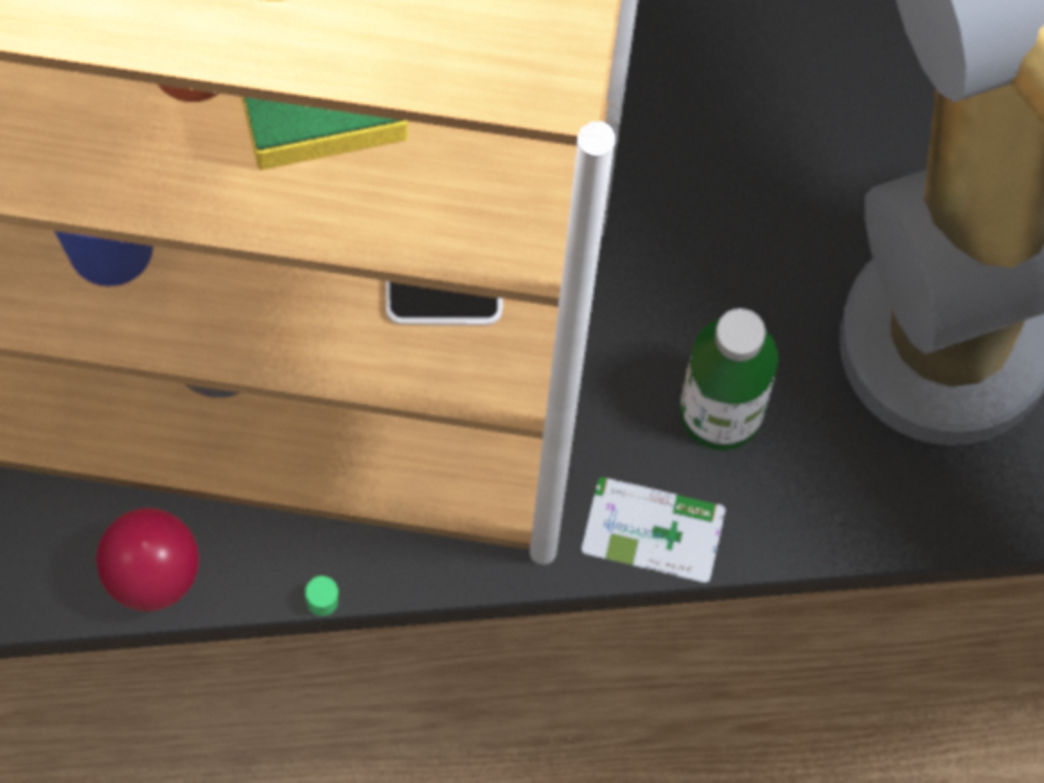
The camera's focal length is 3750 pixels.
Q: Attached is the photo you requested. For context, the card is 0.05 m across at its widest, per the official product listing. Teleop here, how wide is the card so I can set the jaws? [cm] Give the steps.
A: Actual size = 5.0 cm (given)
There's nothing to calculate: the width is 5.0 cm.
